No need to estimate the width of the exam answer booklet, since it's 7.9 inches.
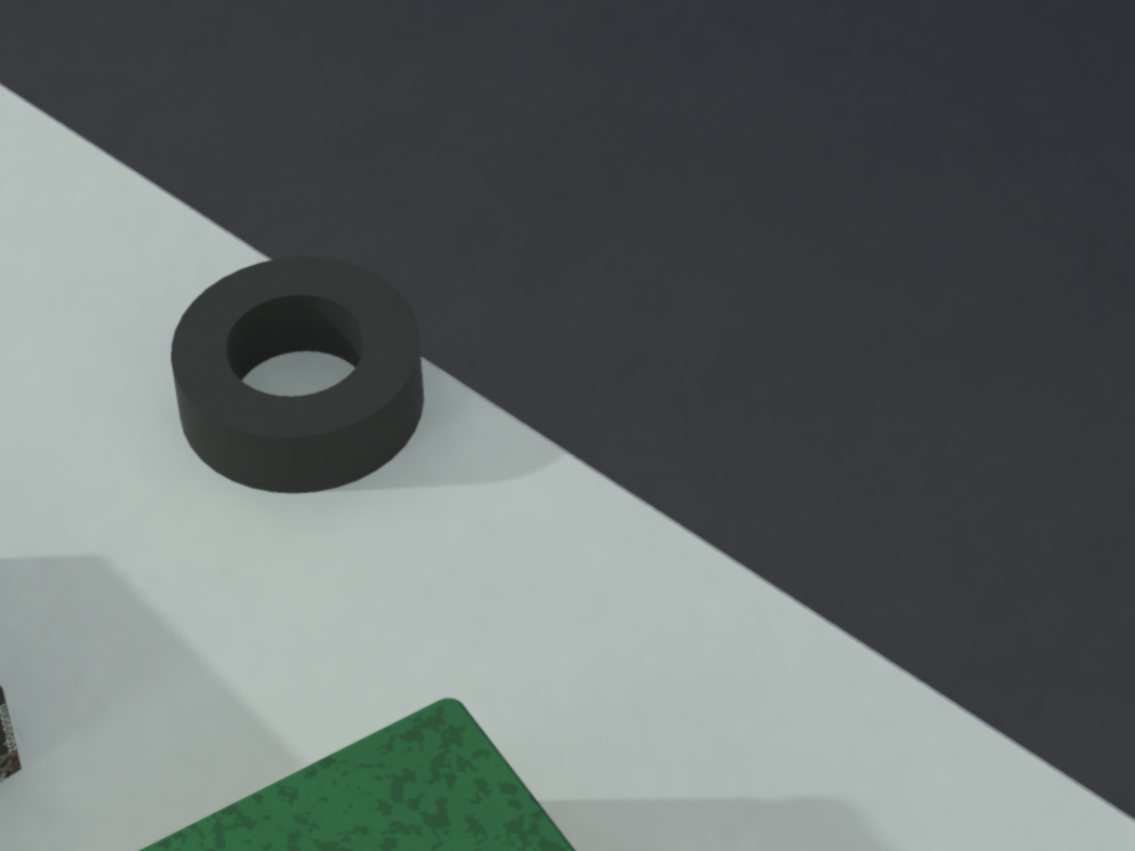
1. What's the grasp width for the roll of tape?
2.2 inches
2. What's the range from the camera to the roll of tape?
29.2 inches
